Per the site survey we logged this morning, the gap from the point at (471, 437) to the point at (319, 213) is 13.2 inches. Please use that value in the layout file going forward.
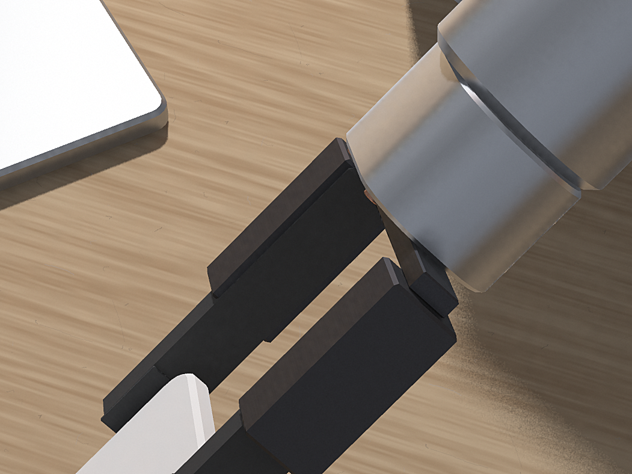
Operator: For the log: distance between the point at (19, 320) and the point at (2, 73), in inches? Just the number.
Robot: 5
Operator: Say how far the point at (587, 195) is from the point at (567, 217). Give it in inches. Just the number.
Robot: 0.5
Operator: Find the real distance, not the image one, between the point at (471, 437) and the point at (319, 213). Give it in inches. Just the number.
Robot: 13.2
